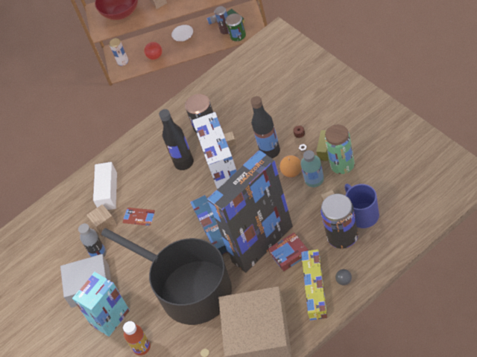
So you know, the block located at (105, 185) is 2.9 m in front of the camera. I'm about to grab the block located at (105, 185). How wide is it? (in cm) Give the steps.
Distance from the camera = 290.0 cm (as stated)
Edges: (93, 185), (115, 186)
Span in the image = √((115 - 93)² + (186 - 185)²) = 22 px
Focal length ≈ 1000 px
Real span = distance from the camera · span in the image / focal length = 290.0 · 22 / 1000 = 6.4 cm
